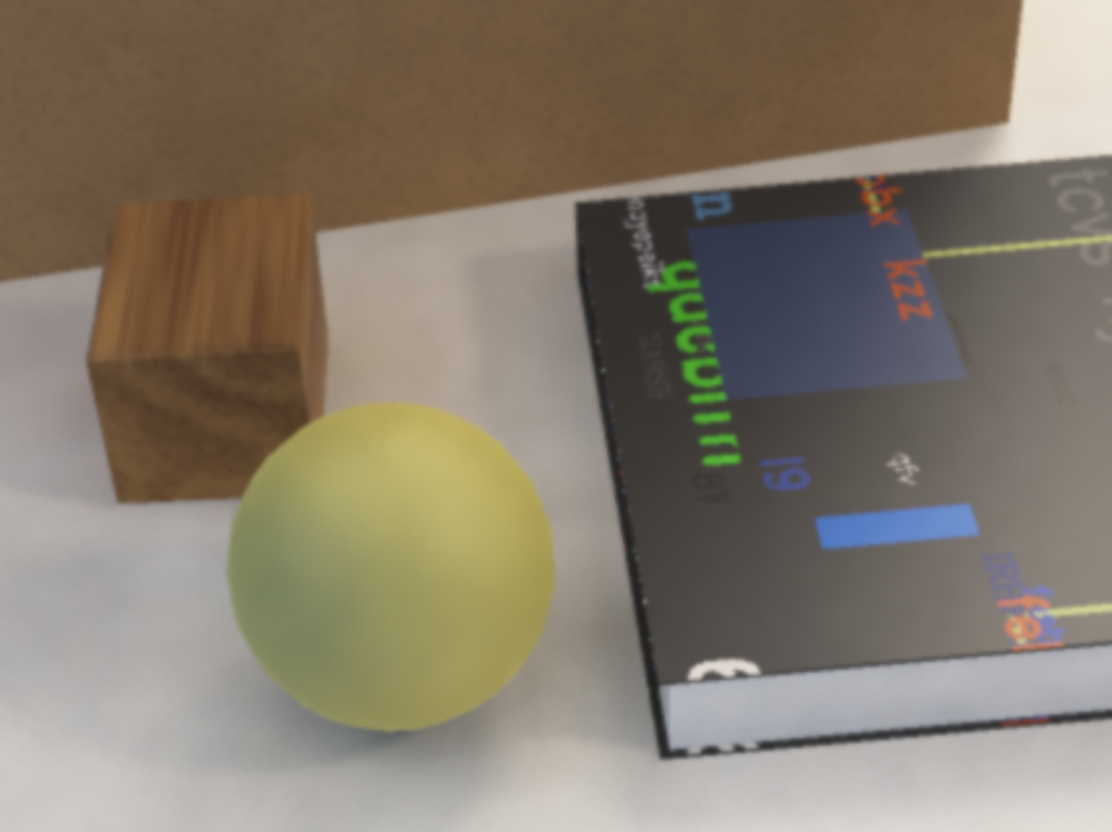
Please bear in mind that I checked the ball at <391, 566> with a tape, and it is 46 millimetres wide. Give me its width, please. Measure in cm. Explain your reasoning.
Physical size = 4.6 cm (from the question)
There's nothing to calculate: the width is 4.6 cm.
